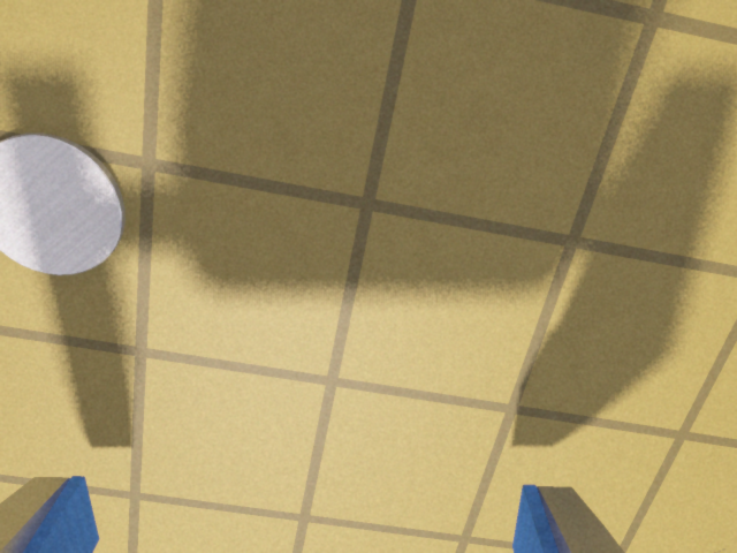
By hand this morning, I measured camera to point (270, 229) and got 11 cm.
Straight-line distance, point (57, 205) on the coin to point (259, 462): 6.9 cm.
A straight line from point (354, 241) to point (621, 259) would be 5.2 cm long.
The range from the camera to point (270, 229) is 11 cm.
